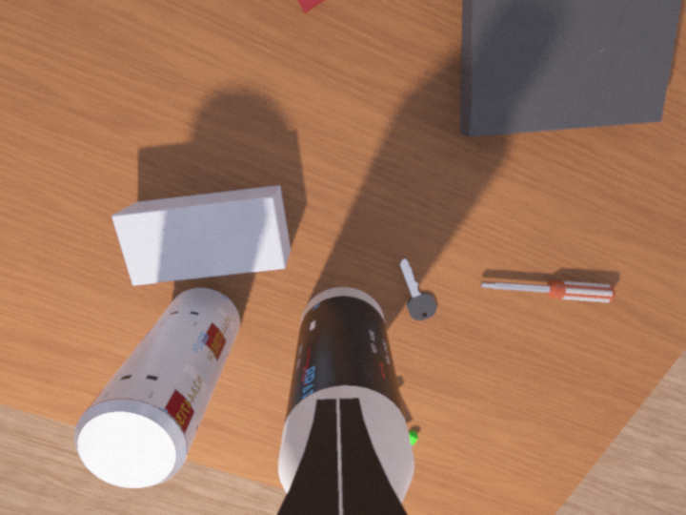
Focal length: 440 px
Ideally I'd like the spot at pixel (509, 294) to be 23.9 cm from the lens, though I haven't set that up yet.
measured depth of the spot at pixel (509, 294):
33 cm
